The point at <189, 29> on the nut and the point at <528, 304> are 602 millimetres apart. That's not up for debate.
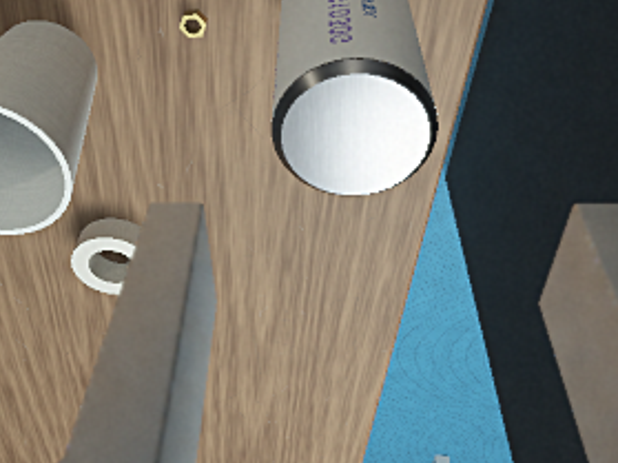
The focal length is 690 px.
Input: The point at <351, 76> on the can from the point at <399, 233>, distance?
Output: 177 millimetres
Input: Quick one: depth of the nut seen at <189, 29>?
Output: 275 millimetres
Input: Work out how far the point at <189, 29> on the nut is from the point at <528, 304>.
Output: 602 millimetres
